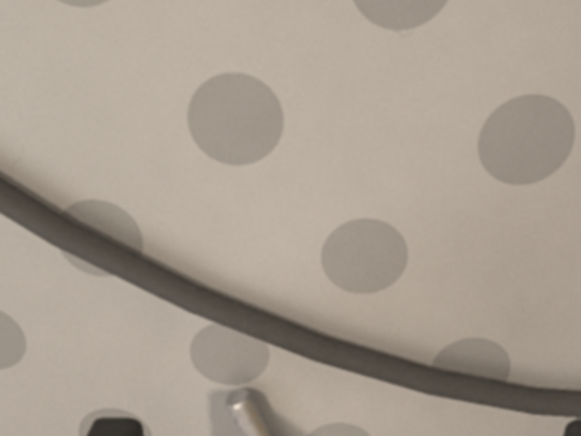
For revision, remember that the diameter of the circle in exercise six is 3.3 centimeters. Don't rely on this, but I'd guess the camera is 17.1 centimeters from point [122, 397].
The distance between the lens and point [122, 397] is 13.8 centimeters.
